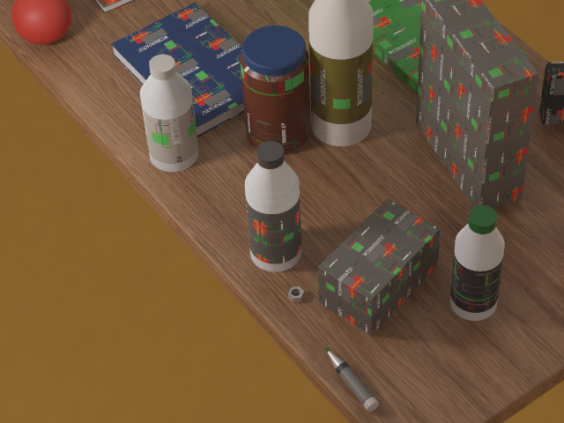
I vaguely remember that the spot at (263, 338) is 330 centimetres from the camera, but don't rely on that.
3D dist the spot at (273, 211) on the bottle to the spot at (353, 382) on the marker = 21 centimetres.
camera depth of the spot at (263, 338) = 278 centimetres.
